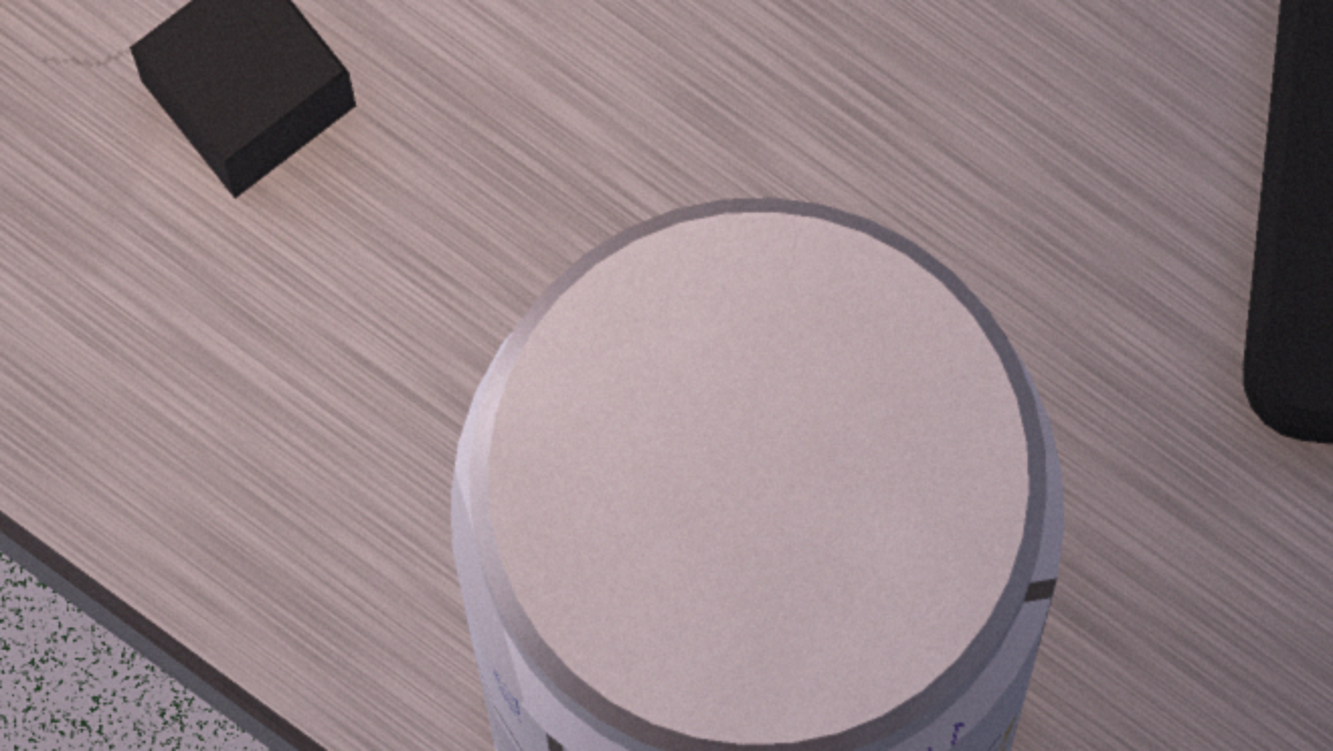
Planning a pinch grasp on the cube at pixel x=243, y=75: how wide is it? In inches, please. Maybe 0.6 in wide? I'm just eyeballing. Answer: 0.8
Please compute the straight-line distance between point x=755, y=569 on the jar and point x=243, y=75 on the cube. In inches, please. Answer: 6.7
